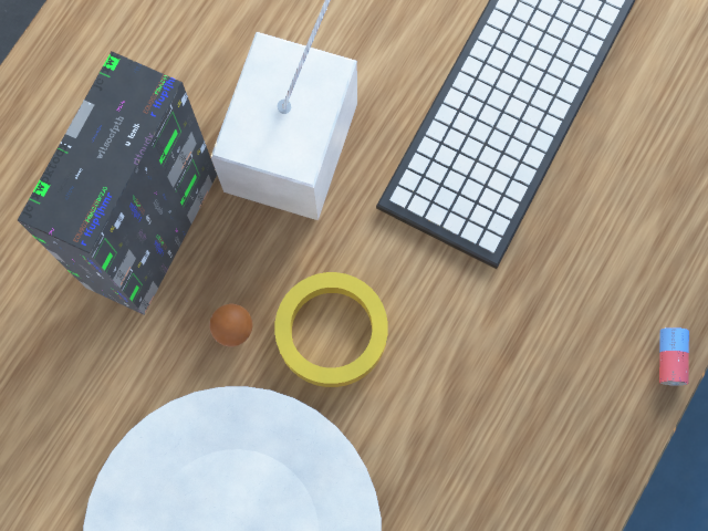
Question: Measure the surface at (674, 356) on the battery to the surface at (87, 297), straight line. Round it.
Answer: Estimated: 22 inches.

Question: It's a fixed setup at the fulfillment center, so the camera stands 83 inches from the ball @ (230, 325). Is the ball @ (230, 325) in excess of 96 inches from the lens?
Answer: Nope

